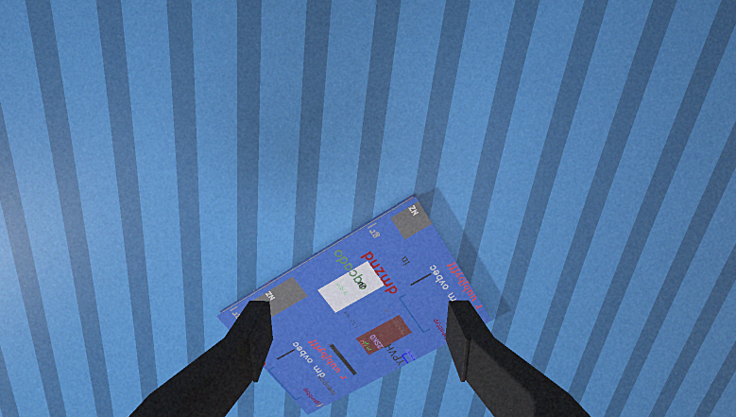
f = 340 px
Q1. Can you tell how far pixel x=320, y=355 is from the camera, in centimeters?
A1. ~34.3 centimeters

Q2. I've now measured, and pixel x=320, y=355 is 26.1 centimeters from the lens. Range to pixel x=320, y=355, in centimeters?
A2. 26.1 centimeters

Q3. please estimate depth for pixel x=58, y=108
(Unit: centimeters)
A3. ~20.4 centimeters

